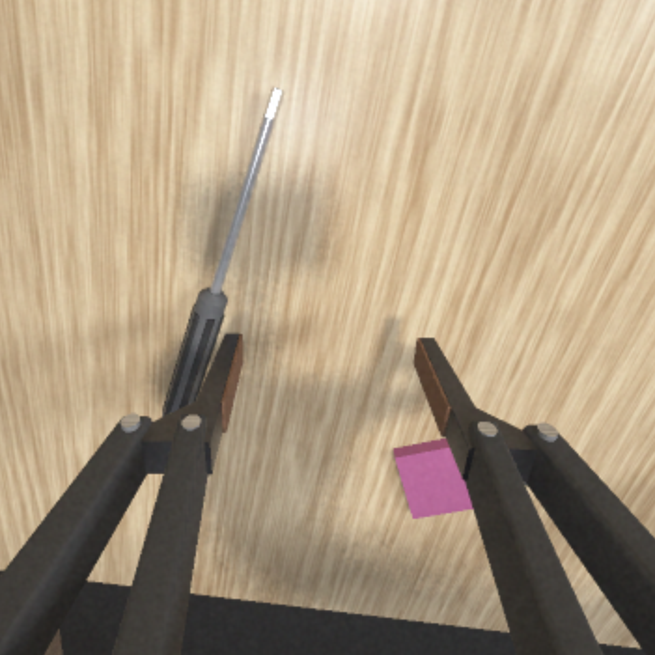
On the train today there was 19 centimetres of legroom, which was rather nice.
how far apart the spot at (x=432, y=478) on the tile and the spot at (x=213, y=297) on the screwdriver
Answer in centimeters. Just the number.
14.9
